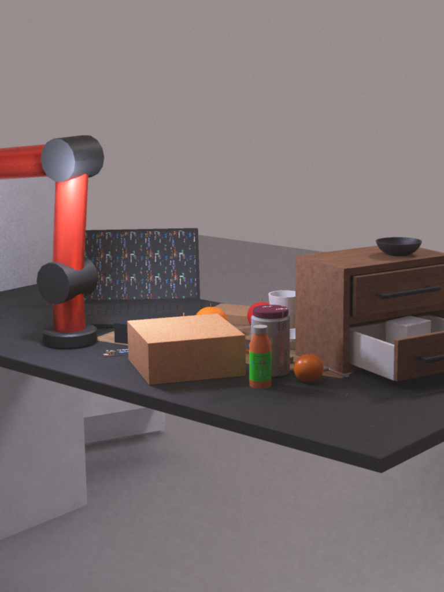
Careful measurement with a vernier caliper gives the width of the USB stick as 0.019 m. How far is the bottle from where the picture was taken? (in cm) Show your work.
Physical size: about 4.5 cm
Opposite edges: (249, 356), (270, 356)
Size in pixels = 270 - 249 = 21 px
Focal length: about 1140 px
Distance = focal length * physical size / size in pixels = 1140 * 4.5 / 21 = 244.3 cm
